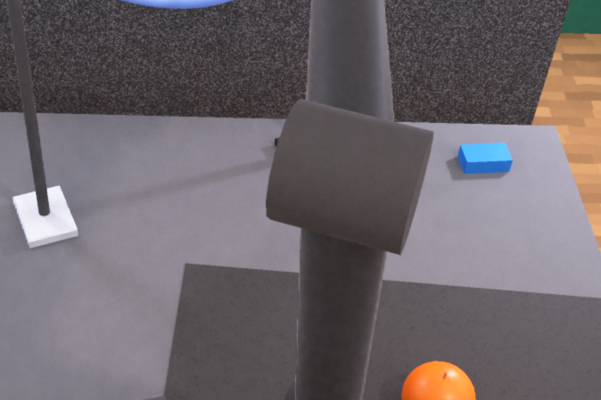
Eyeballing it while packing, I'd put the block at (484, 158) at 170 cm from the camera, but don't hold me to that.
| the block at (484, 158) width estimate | 4 cm |
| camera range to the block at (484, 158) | 140 cm |
